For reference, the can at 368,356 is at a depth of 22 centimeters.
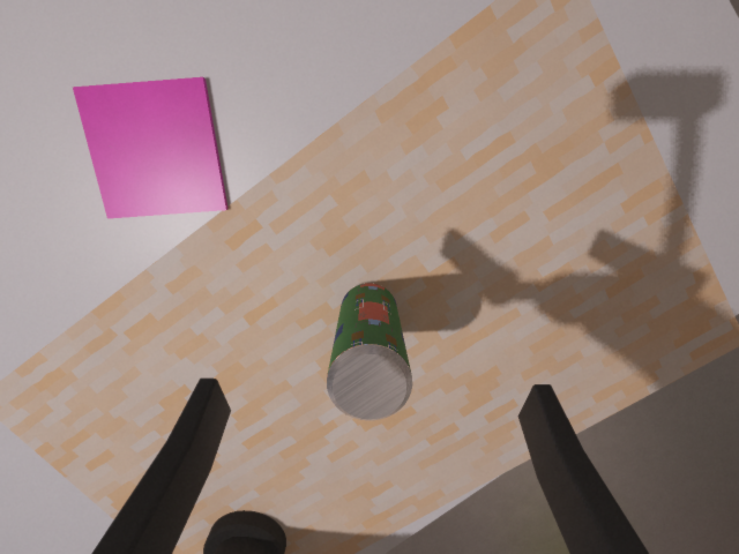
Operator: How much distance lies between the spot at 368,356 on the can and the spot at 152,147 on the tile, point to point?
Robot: 25.5 centimeters
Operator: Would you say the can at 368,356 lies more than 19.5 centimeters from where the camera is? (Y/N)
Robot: Y
